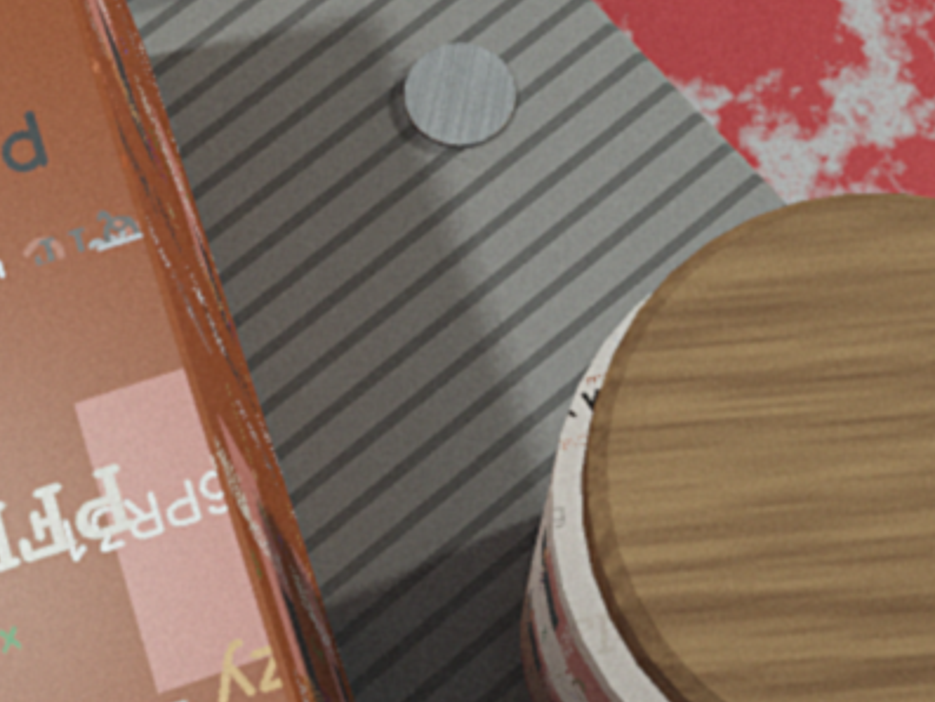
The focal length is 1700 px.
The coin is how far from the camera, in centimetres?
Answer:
34.9
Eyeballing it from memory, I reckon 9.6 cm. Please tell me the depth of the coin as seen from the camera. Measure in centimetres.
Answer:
34.9
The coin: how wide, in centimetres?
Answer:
2.2
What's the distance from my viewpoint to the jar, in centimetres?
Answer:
17.8
